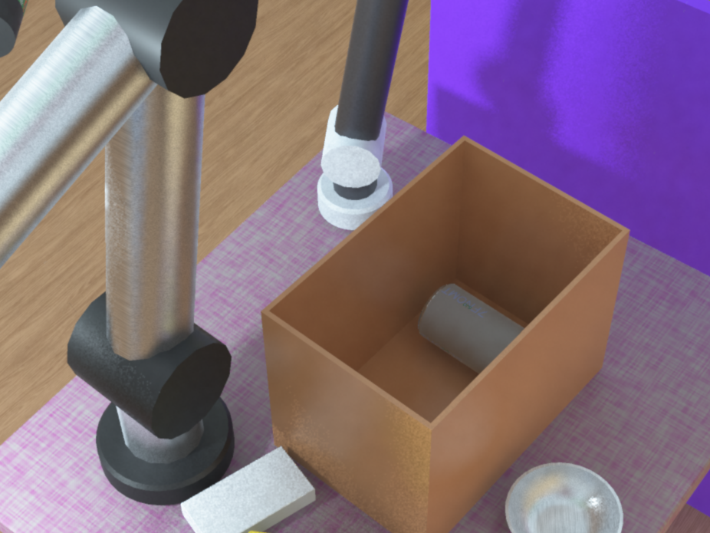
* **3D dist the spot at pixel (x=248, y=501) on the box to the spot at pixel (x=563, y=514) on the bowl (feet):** 1
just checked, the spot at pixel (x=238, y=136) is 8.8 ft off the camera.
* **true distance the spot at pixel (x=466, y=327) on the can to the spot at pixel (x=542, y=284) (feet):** 0.3
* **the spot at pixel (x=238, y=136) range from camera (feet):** 8.8
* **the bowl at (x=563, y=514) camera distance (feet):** 4.5
